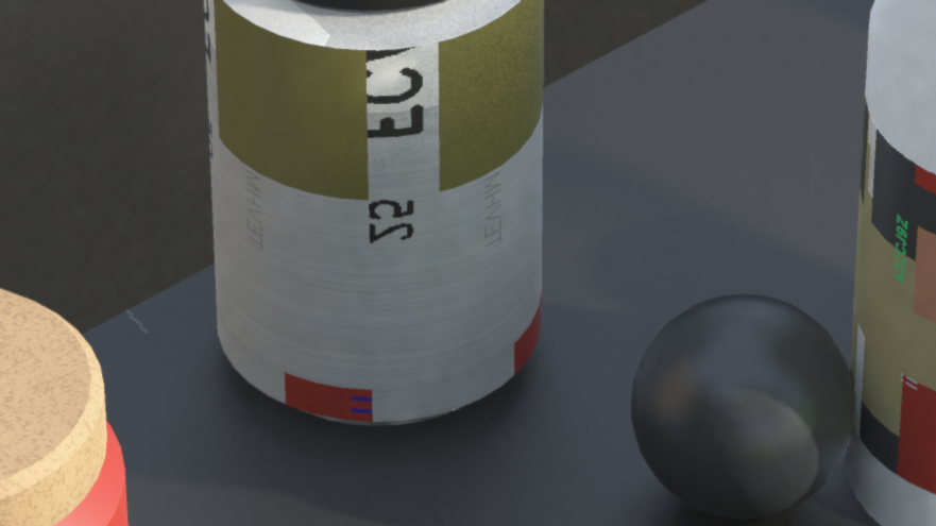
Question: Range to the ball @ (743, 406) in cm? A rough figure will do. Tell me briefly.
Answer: Roughly 102 centimeters.

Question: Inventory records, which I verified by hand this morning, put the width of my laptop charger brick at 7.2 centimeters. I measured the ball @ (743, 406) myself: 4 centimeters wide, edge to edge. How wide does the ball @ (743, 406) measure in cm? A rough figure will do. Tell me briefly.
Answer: 4 centimeters

